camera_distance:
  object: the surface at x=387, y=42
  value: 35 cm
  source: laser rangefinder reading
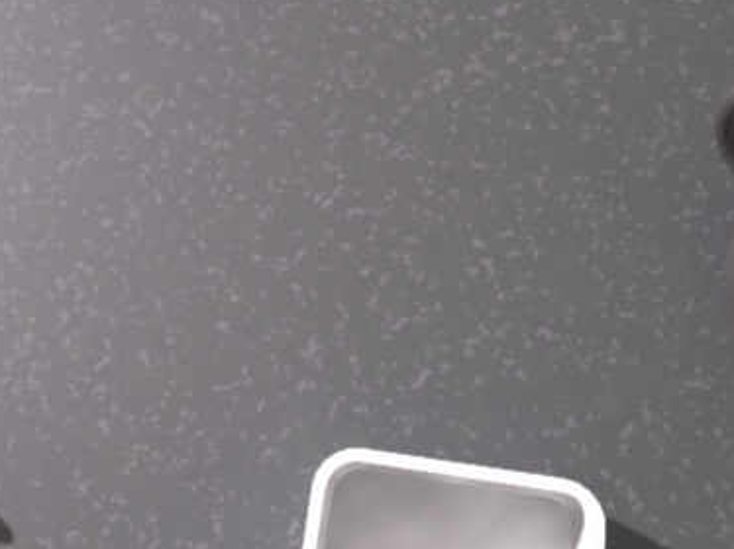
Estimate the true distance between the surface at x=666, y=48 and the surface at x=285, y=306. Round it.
In the real scene, the surface at x=666, y=48 and the surface at x=285, y=306 are separated by 15 cm, point to point.
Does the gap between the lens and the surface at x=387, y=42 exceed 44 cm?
nope
